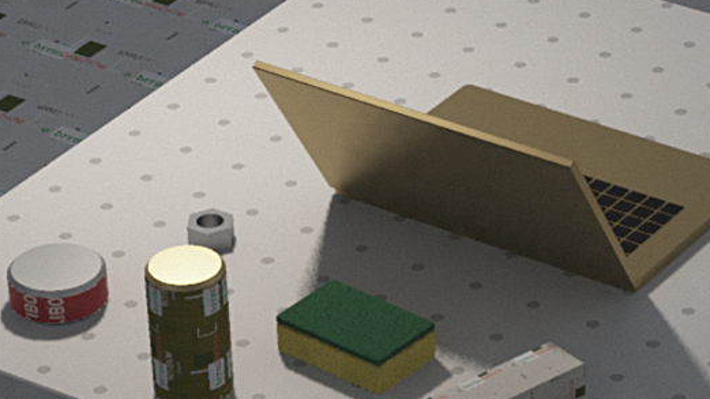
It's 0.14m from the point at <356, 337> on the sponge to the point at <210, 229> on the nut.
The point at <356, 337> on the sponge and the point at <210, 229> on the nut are 0.14m apart.
